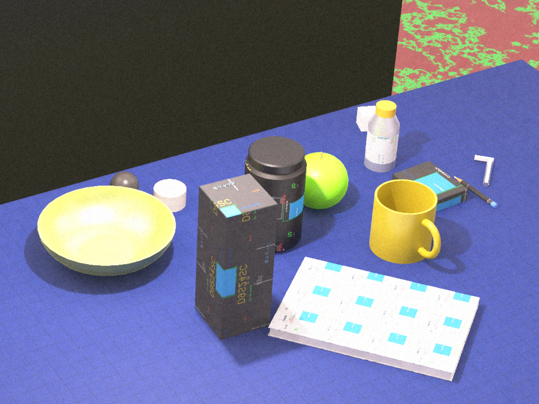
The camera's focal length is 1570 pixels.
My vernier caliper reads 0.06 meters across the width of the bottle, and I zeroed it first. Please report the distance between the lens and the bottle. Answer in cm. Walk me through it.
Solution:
Real size = 6.0 cm (as stated)
Endpoints: (367, 134), (398, 137)
Apparent size = sqrt((398 - 367)^2 + (137 - 134)^2) = 31 px
Depth = focal length * real size / apparent size = 1570 * 6.0 / 31 = 303.9 cm
